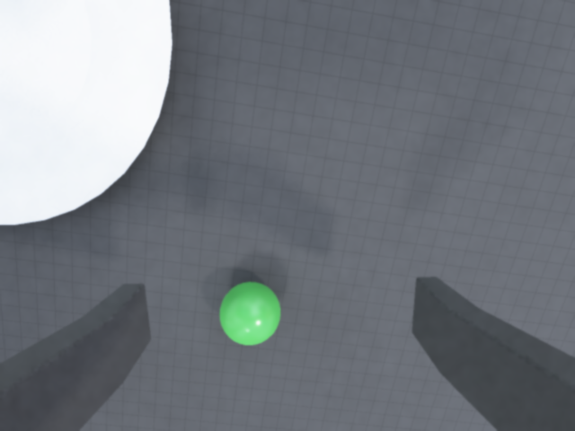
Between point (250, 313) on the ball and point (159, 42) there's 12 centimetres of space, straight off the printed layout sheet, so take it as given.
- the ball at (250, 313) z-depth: 15 centimetres.
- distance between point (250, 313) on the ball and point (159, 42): 12 centimetres.
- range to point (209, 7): 14.1 centimetres.
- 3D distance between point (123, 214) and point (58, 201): 2.7 centimetres.
